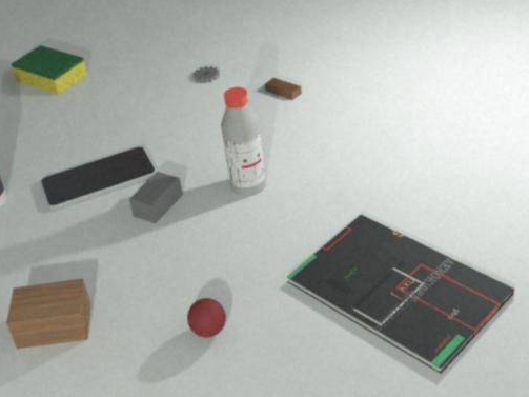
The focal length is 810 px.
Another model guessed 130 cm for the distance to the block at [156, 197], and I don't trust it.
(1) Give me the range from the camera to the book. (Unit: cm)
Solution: 89 cm, roughly.
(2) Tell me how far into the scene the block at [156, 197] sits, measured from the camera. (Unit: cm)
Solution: It's roughly 106 cm from the lens.
